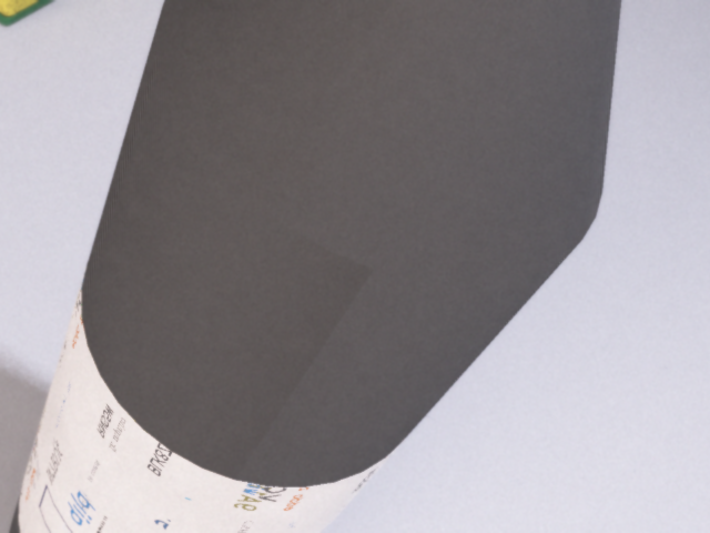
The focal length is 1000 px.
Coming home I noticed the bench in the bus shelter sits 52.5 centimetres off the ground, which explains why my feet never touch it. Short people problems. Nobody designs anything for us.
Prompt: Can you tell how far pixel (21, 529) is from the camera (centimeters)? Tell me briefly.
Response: The camera is separated from pixel (21, 529) by 30.1 centimetres.

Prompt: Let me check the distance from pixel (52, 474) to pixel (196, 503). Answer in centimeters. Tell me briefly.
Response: Straight-line distance, pixel (52, 474) to pixel (196, 503): 5.7 centimetres.

